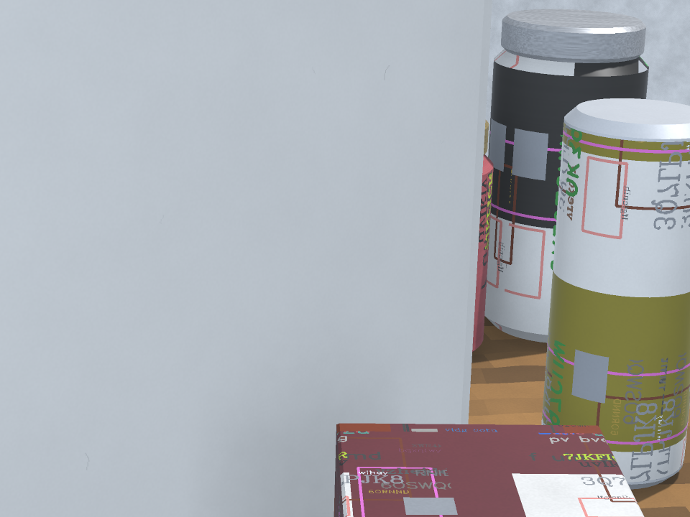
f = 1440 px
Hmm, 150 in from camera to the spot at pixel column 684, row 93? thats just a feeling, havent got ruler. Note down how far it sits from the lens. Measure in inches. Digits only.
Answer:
125.3
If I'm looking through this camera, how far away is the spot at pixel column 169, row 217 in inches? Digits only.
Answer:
14.1
